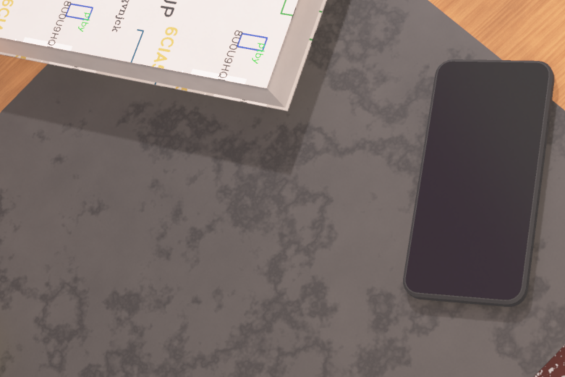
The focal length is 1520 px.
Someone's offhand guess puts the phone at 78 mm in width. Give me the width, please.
70 mm
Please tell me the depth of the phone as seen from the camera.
856 mm
